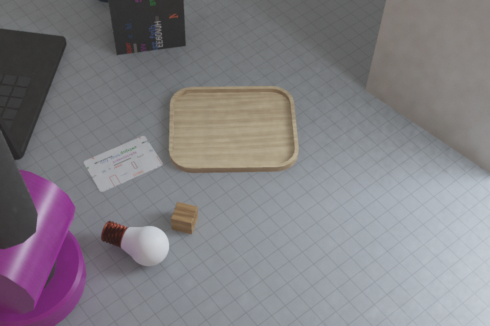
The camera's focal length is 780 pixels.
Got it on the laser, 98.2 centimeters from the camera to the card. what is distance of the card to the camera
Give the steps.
Depth = 98.2 cm (given)
Answer: 98.2 cm
